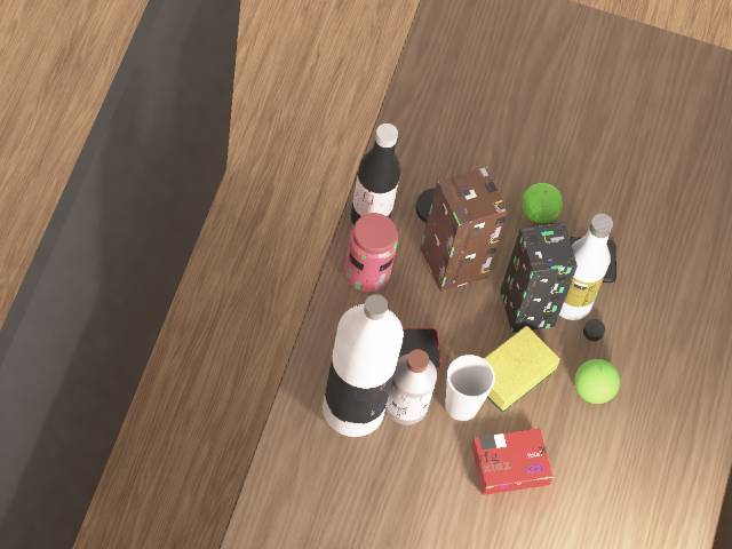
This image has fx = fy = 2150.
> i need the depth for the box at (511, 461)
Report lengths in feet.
9.9 ft
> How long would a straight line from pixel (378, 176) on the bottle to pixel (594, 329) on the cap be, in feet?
1.3 ft
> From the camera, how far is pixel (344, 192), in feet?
13.8 ft
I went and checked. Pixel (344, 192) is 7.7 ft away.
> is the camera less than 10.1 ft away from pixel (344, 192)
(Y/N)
Y
